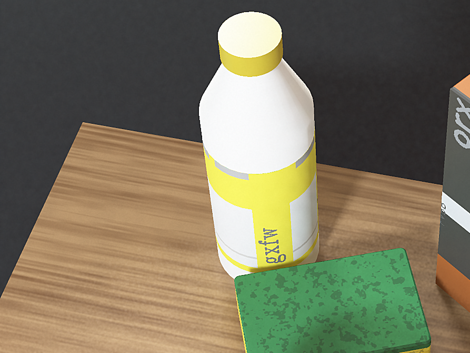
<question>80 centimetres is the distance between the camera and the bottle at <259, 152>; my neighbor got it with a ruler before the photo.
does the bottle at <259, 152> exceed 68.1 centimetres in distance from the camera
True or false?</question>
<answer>True.</answer>
